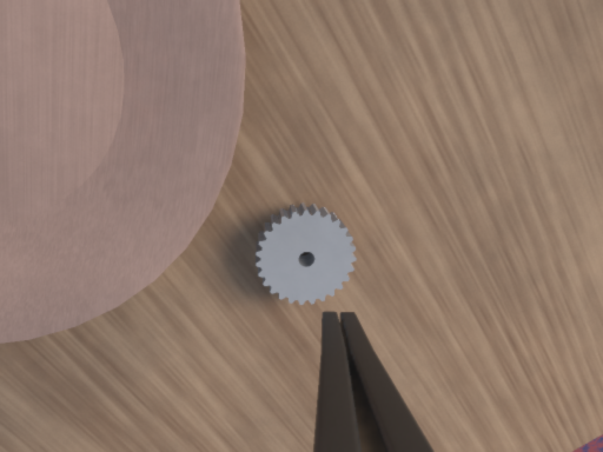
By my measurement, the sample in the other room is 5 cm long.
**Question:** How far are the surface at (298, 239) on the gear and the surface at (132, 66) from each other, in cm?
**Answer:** approx. 10.4 cm

